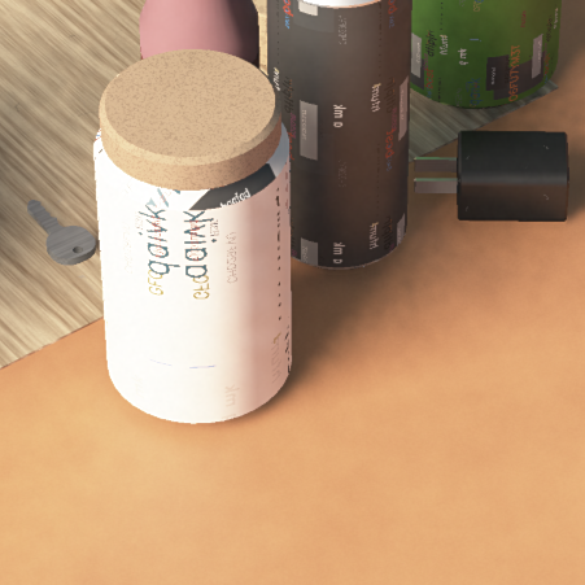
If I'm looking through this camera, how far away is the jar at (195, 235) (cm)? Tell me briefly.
I'd estimate 108.4 cm.
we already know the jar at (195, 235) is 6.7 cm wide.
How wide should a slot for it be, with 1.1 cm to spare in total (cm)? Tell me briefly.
That comes to 7.8 cm.
